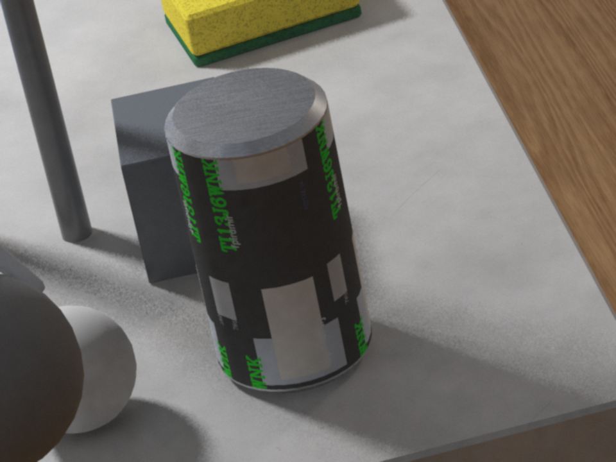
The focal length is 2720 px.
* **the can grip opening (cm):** 6.5
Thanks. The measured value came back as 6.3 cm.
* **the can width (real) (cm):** 6.3
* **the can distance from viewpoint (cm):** 104.3
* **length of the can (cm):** 13
